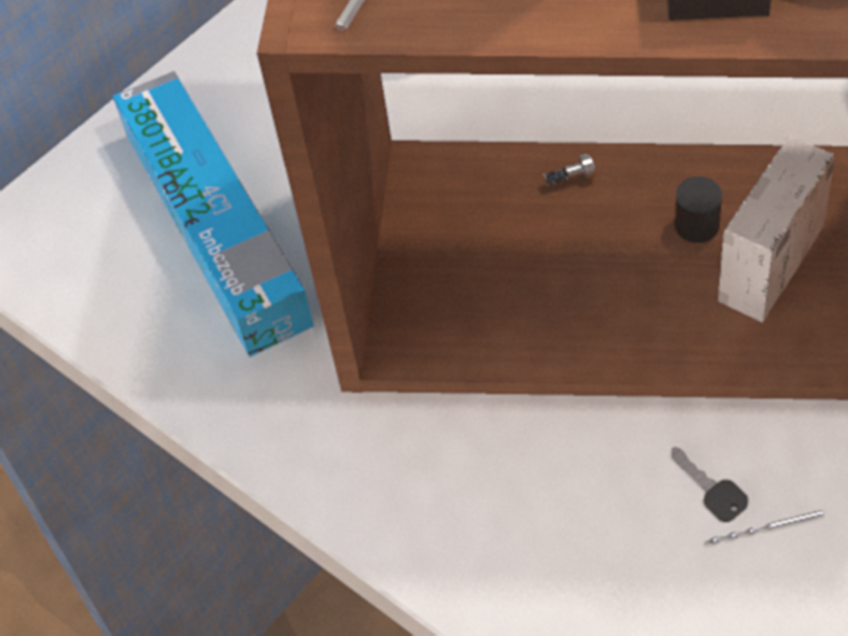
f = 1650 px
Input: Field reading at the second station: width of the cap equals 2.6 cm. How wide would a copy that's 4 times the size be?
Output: 10.4 cm.
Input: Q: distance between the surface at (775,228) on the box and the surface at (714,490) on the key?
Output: 14.7 cm.
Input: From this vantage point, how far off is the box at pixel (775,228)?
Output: 91.3 cm.
